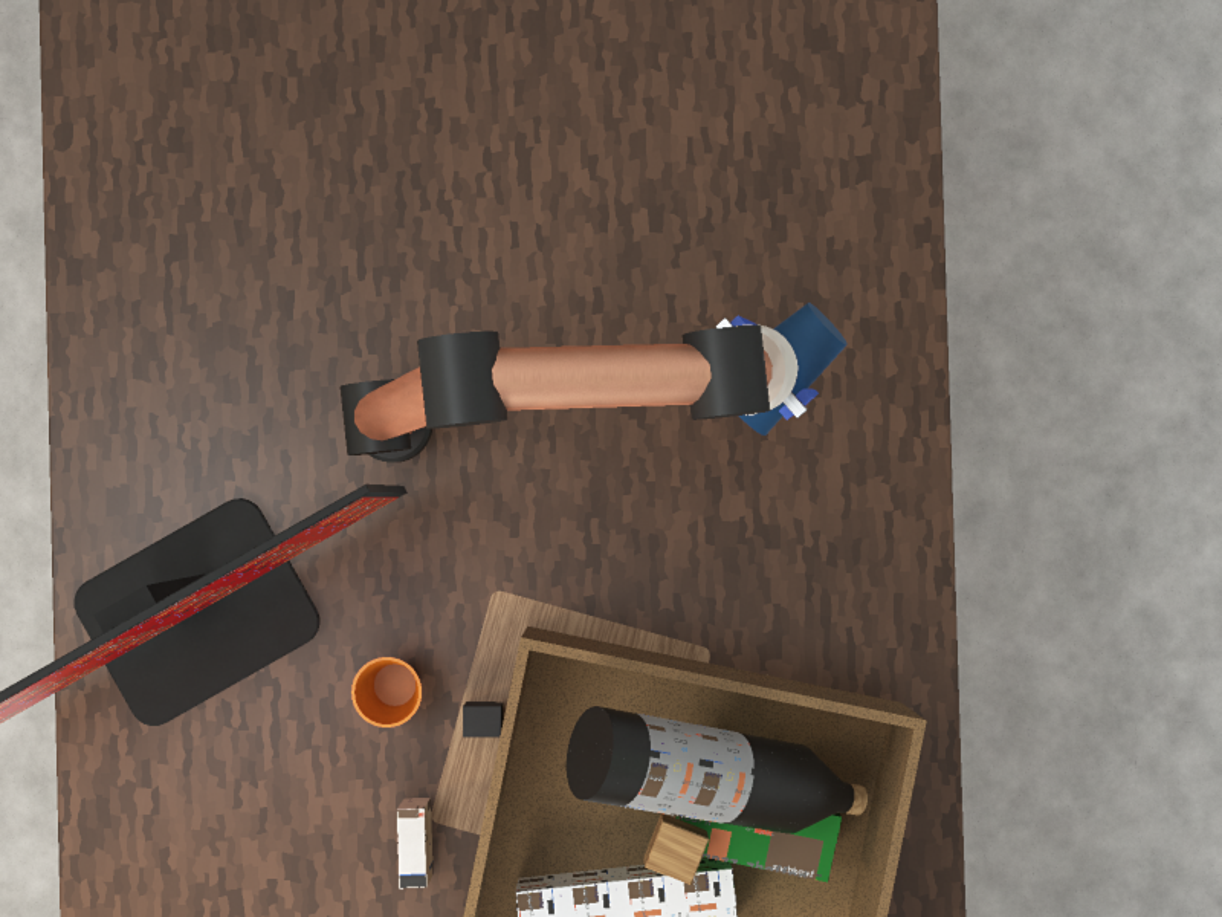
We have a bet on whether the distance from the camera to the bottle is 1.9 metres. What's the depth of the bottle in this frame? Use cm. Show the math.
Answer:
Physical span ~ 8.4 cm
Opposite edges: (709, 820), (725, 731)
Apparent span = sqrt((725 - 709)**2 + (820 - 731)**2) = 90 px
Focal length ~ 2030 px
Distance = focal length * physical span / apparent span = 2030 * 8.4 / 90 = 189.5 cm
